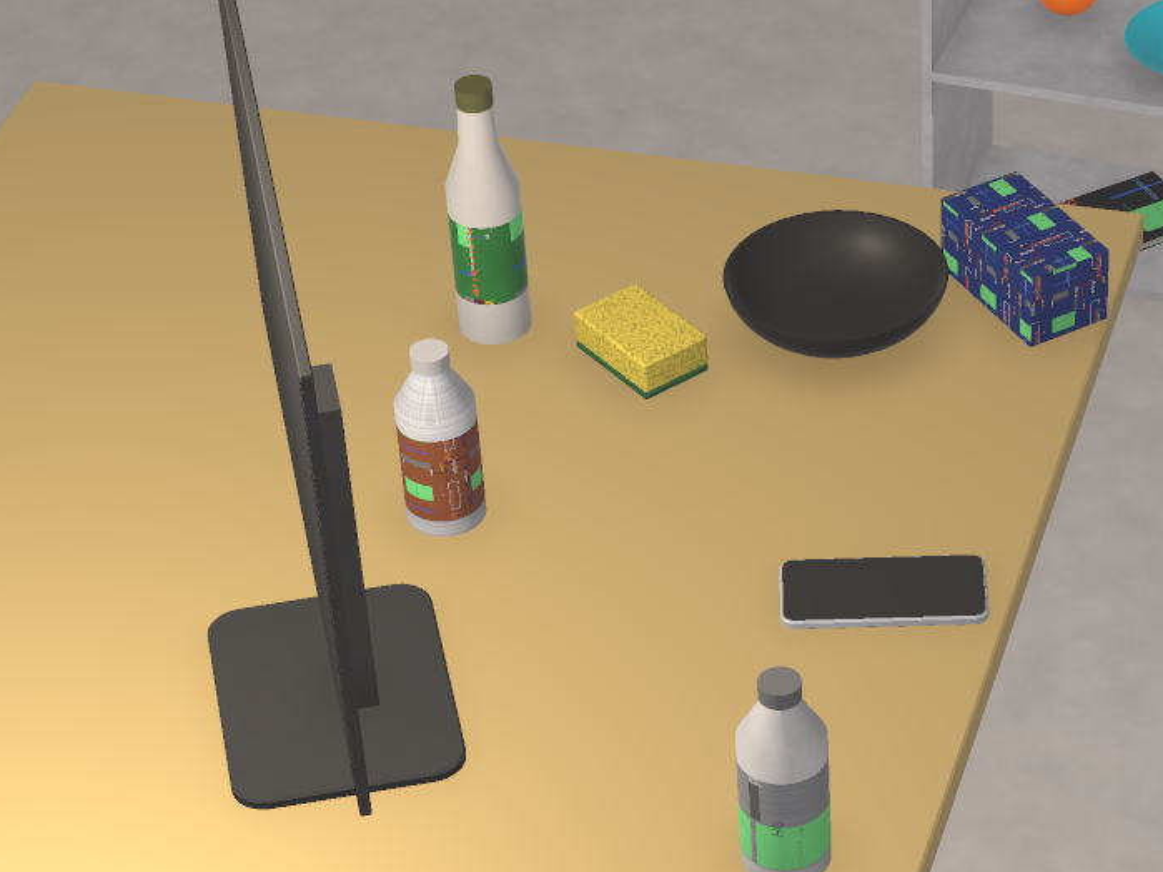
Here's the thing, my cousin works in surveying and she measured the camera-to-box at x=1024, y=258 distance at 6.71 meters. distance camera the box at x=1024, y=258 6.71 meters
